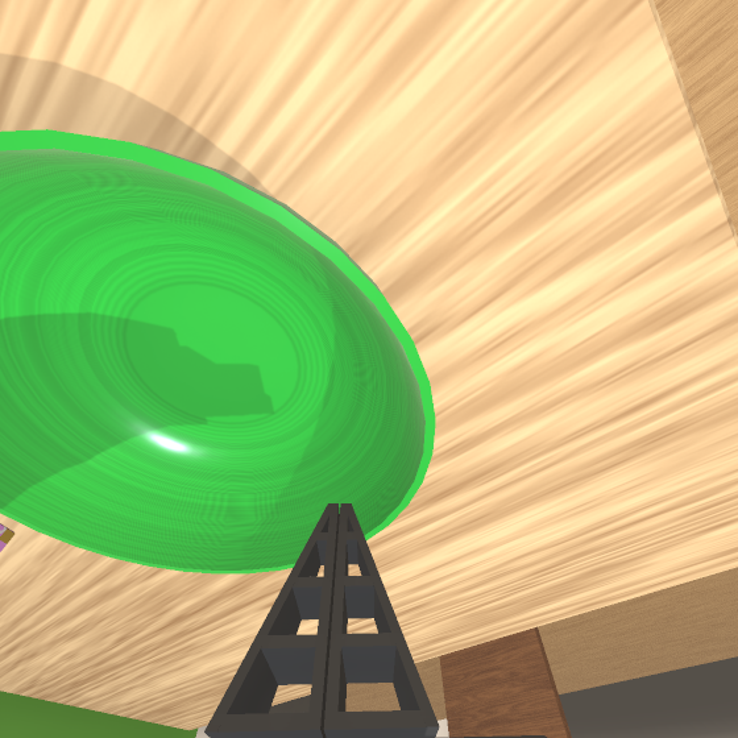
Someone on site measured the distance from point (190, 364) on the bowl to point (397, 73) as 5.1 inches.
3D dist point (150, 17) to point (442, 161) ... 3.5 inches.
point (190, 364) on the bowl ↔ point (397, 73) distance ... 5.1 inches.
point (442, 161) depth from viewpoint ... 4.7 inches.
